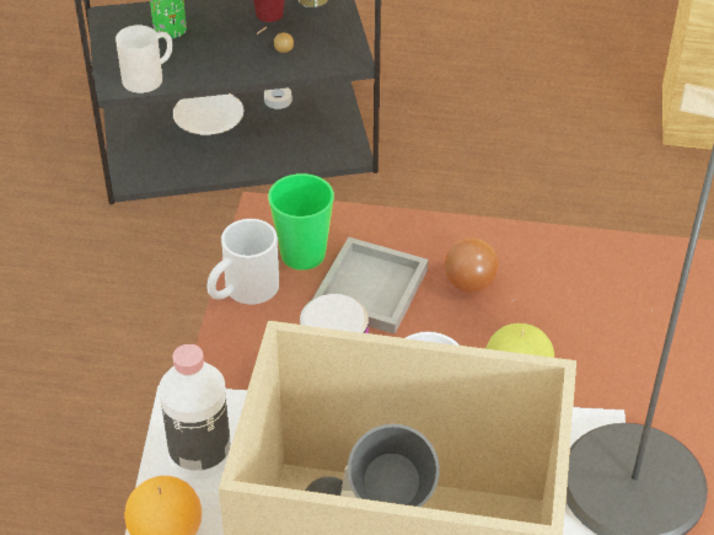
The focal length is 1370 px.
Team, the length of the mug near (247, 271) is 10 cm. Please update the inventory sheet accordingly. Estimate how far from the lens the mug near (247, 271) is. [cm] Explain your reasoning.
Real size = 10.0 cm, as given
Opposite edges: (243, 219), (243, 303)
Size in pixels = 303 - 219 = 84 px
Distance from the camera = focal length * real size / size in pixels = 1370 * 10.0 / 84 = 163.1 cm
